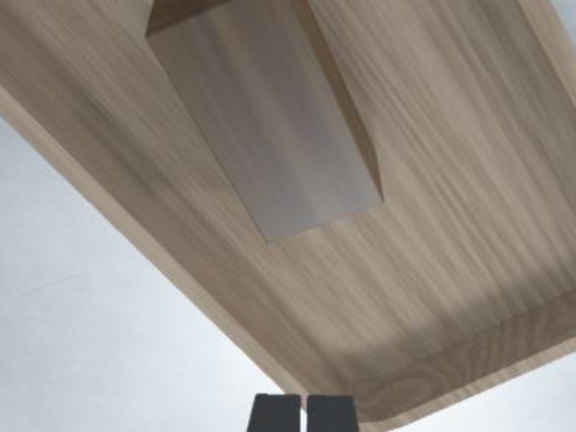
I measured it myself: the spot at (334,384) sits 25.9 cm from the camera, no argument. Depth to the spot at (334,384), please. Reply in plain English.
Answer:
25.9 cm, going by the figure you gave.
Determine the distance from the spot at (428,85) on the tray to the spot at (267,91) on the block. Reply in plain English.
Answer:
4.4 cm
